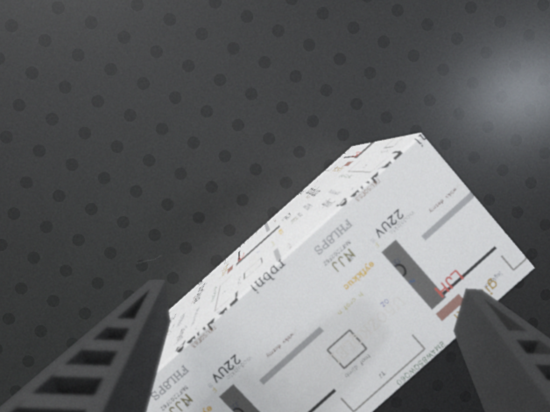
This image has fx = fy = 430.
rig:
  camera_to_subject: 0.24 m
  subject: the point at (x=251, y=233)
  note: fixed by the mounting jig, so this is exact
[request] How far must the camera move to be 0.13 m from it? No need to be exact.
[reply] 0.11 m.
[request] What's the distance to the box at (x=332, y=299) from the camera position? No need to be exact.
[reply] 0.15 m.
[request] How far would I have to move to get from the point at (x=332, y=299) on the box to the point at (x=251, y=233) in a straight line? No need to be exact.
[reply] 0.1 m.
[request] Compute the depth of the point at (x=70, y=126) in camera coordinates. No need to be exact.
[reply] 0.23 m.
